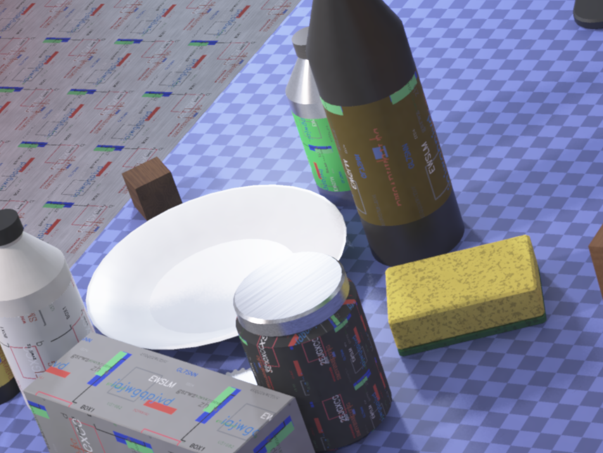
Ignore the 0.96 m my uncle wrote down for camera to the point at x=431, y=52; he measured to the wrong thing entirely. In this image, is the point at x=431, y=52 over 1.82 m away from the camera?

Yep.

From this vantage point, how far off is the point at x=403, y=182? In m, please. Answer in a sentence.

It's about 1.96 m away.

